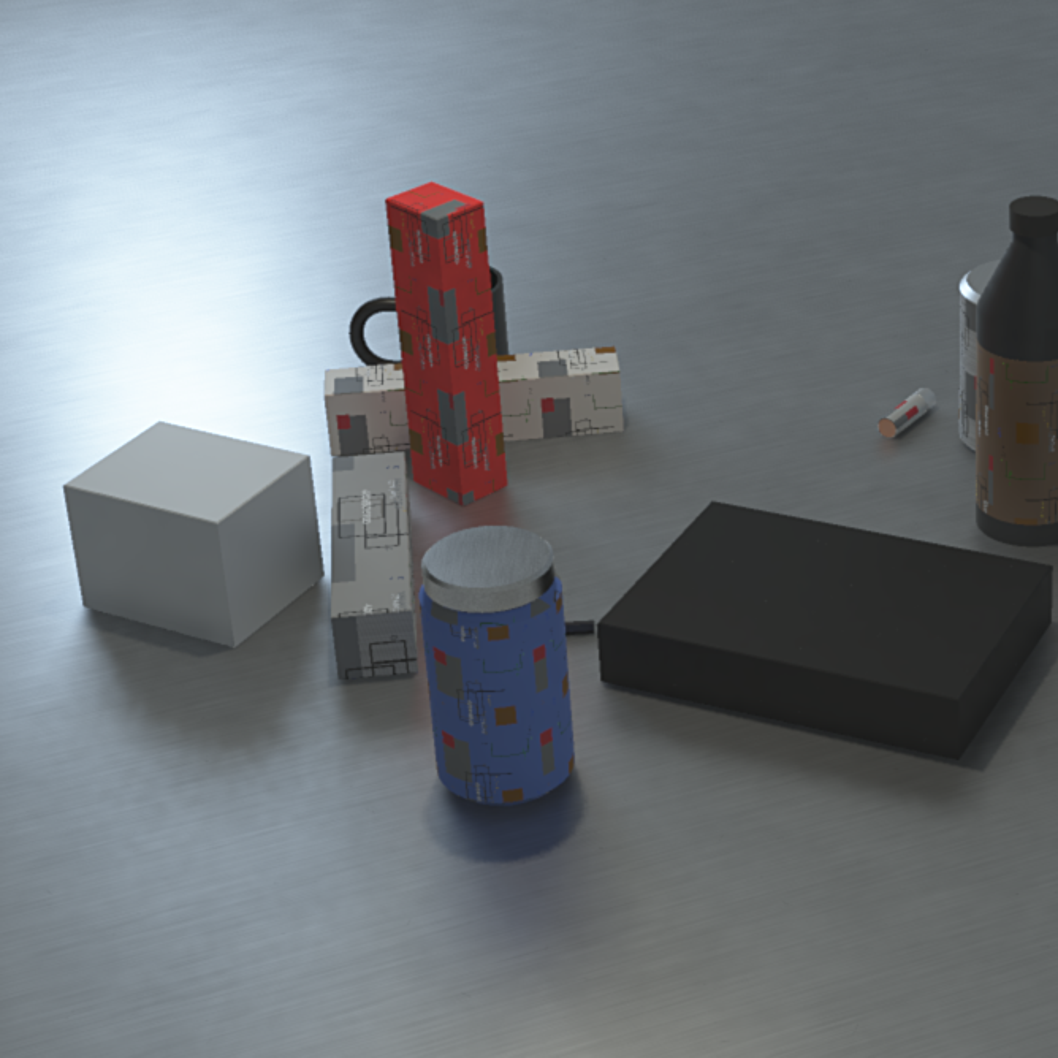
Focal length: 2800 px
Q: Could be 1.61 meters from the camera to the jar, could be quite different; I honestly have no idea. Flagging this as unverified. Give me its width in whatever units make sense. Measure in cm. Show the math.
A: Distance from the camera ≈ 141.5 cm
Edge pixels: (426, 671), (565, 660)
Size in the image = sqrt((565 - 426)^2 + (671 - 660)^2) = 139 px
Actual size = distance from the camera * size in the image / focal length = 141.5 * 139 / 2800 = 7.0 cm
